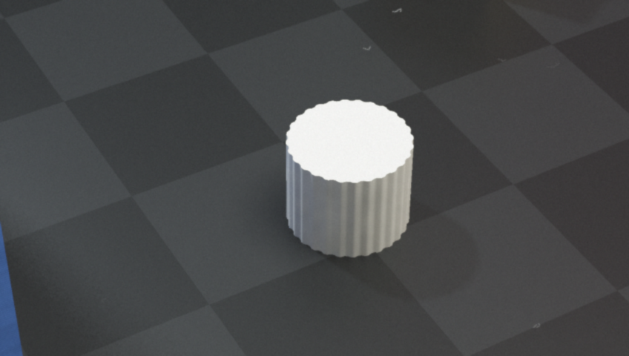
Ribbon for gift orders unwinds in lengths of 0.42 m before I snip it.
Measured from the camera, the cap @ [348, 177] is 0.423 m away.
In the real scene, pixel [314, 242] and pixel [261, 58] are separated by 0.086 m, point to point.
